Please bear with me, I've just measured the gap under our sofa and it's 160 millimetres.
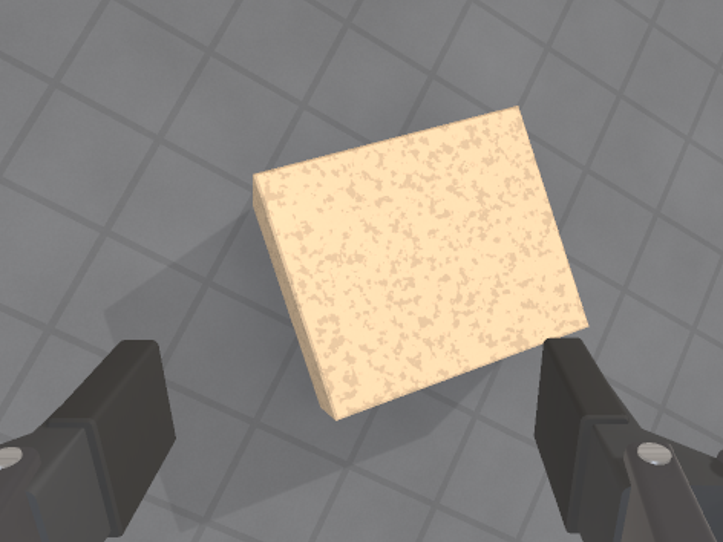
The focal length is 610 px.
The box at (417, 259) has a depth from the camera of 179 millimetres.
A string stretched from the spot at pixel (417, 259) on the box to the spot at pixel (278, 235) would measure 40 millimetres.
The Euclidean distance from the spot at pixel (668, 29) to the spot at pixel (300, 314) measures 199 millimetres.
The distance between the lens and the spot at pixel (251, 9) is 222 millimetres.
